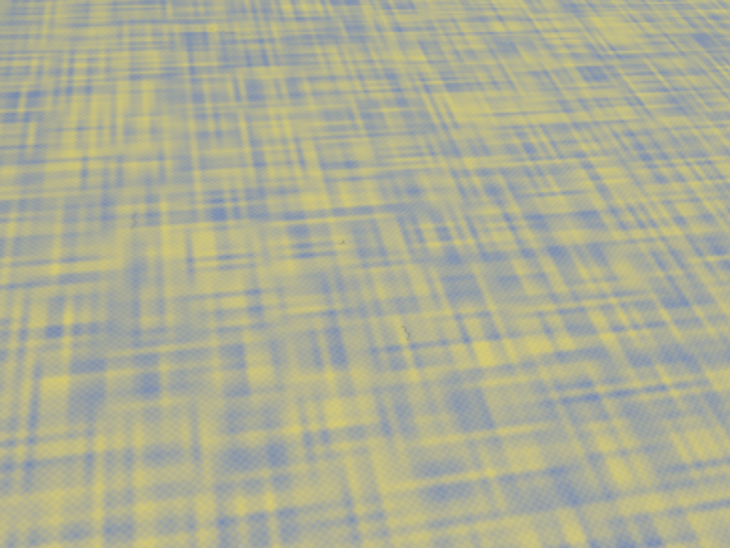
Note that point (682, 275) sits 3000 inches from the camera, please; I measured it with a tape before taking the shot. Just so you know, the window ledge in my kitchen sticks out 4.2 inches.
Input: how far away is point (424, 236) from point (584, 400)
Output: The distance is about 2.9 inches.
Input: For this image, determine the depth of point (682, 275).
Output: That 3000 inches doesn't fit this picture. I'd estimate 10.3 inches.
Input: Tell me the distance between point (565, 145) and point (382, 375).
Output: roughly 5.1 inches
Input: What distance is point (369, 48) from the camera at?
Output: Roughly 13.7 inches.
